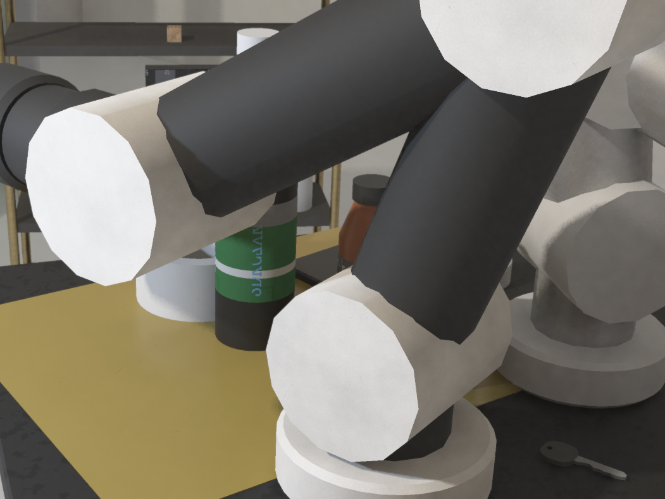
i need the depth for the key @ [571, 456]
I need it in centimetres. Around 73.1 centimetres.
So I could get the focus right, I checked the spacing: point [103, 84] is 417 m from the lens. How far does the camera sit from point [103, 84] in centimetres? Roughly 417 centimetres. The 417 m figure must have the wrong number or unit.
